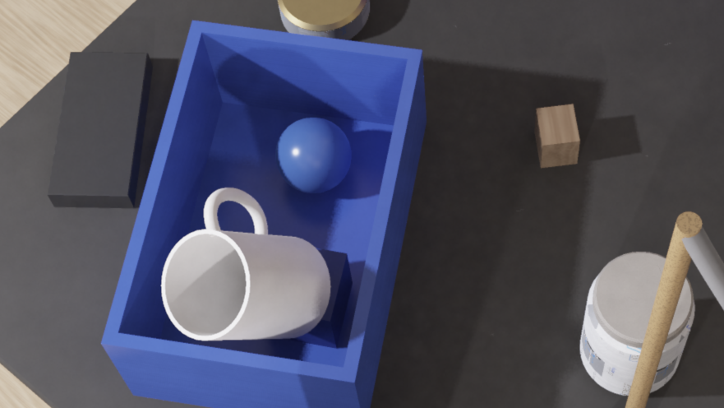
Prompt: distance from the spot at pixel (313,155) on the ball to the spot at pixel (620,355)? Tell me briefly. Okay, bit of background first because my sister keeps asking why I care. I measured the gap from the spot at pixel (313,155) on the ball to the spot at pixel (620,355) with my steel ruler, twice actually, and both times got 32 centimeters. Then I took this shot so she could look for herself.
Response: Based on your figure, 32 centimeters.

